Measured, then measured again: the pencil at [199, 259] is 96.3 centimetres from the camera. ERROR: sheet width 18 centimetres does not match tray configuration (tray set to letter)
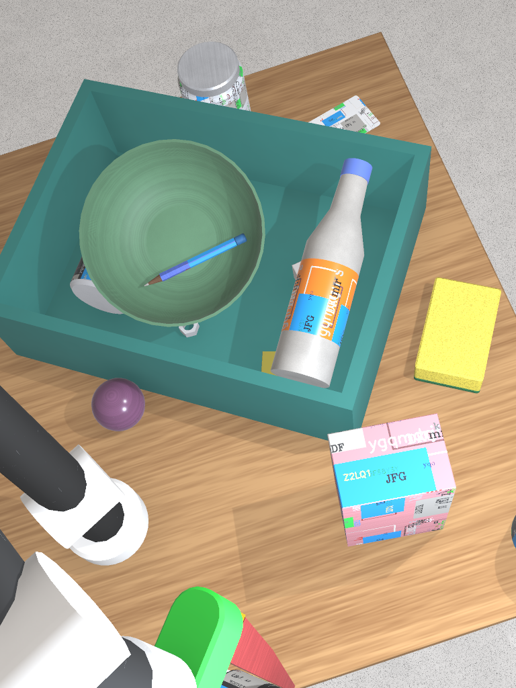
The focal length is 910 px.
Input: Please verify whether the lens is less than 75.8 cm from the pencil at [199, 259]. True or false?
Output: False.
